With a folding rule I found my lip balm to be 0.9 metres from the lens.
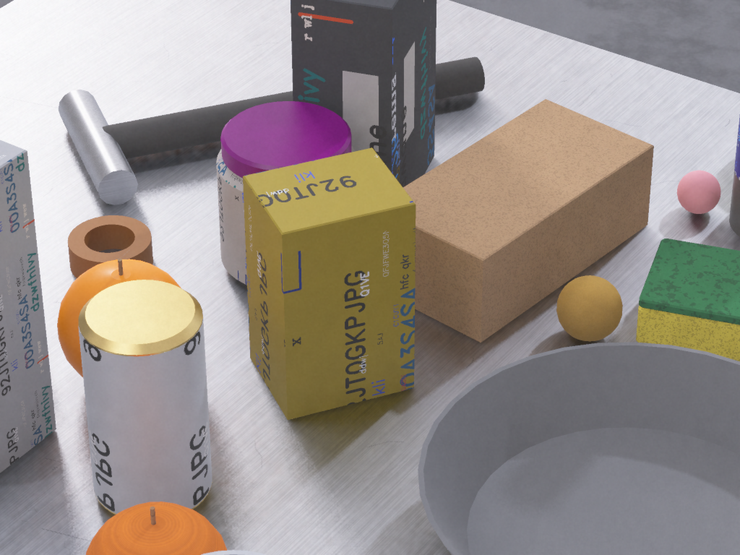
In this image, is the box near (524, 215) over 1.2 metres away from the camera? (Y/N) Y.
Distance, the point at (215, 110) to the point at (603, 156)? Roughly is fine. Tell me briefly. My estimate is 0.3 metres.
